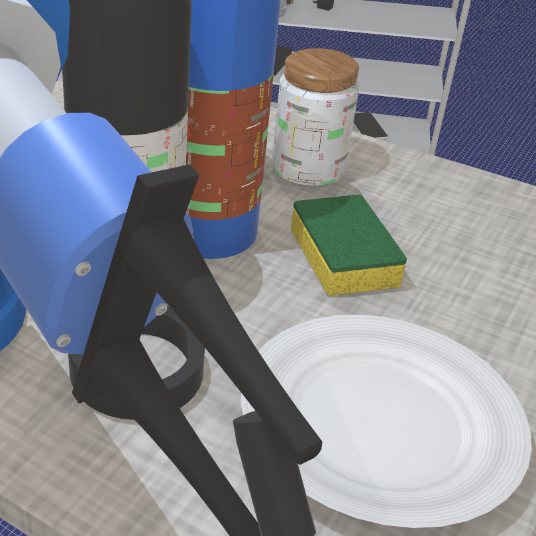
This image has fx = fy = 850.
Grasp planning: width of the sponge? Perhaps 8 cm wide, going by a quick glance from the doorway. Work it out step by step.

Distance from the camera: about 69.8 cm
Endpoints: (311, 264), (382, 224)
Span in pixels = sqrt((382 - 311)^2 + (264 - 224)^2) = 81 px
Physical span = distance from the camera * span in pixels / focal length = 69.8 * 81 / 850 = 6.7 cm
